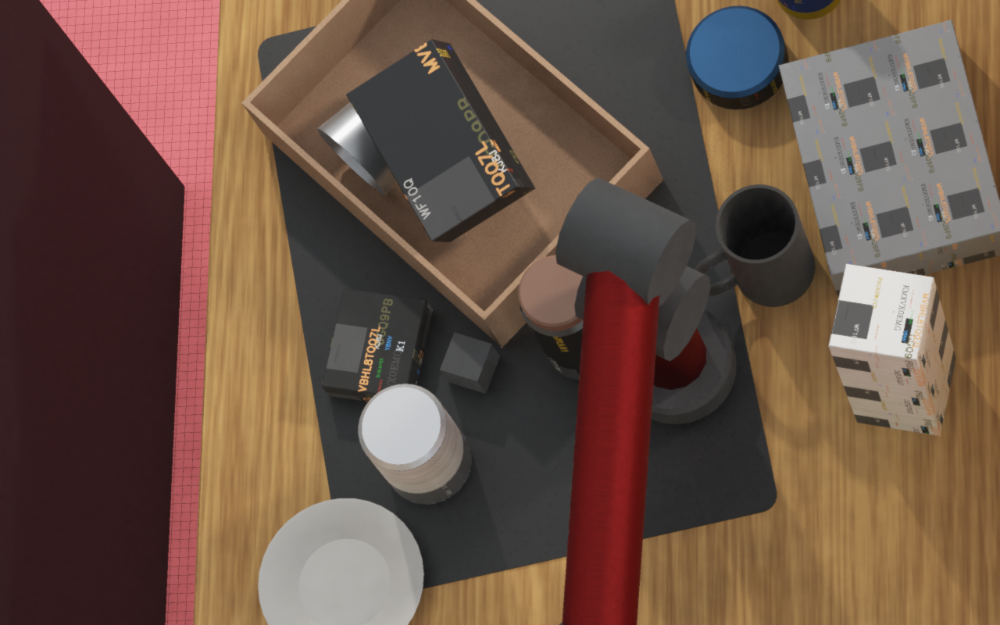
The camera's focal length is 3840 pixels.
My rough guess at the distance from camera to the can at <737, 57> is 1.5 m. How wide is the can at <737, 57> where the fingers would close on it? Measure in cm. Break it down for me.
Depth ≈ 326.8 cm
Edges: (691, 75), (783, 39)
Span in pixels = √((783 - 691)² + (75 - 39)²) = 99 px
Actual span = depth · span in pixels / focal length = 326.8 · 99 / 3840 = 8.4 cm
